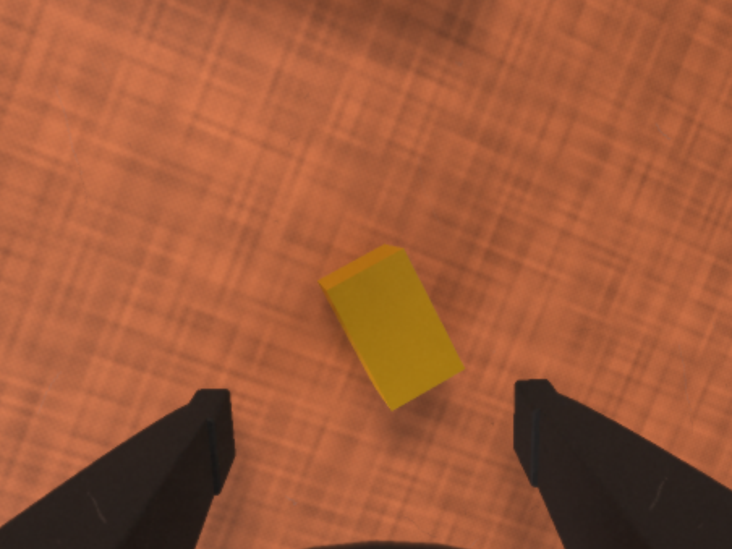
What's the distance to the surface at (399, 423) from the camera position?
About 17.5 centimetres.

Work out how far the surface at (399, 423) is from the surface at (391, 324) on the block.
About 4 centimetres.

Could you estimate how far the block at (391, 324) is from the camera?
About 14.9 centimetres.

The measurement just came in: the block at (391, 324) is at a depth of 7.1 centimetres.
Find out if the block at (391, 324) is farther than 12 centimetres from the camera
No.

